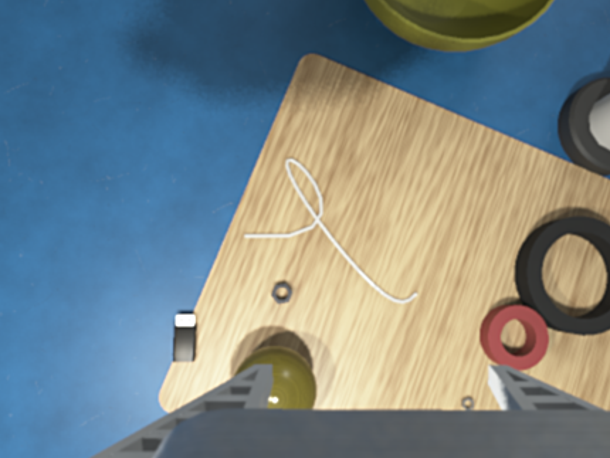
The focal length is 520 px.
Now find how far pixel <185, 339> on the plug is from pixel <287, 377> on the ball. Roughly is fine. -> 4 inches or so.
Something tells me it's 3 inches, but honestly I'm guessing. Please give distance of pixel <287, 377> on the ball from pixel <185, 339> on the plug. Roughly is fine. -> 4 inches or so.
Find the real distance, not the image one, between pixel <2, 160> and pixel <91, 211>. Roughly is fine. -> The distance is about 3 inches.
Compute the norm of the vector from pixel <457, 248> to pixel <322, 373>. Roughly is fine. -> Somewhere around 6 inches.
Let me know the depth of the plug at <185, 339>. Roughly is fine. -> Roughly 17 inches.
